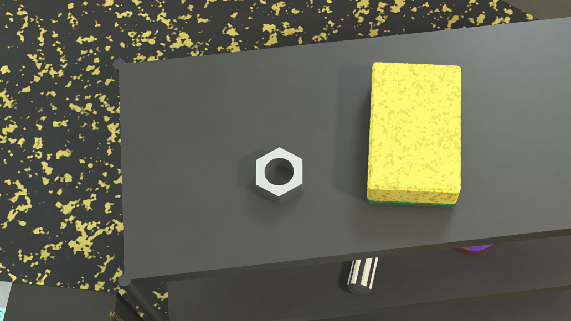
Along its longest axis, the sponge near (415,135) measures 101 mm.
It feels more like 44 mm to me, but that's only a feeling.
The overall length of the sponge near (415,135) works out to 101 mm.
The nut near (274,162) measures 32 mm across.
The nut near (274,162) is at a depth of 674 mm.
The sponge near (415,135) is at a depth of 658 mm.
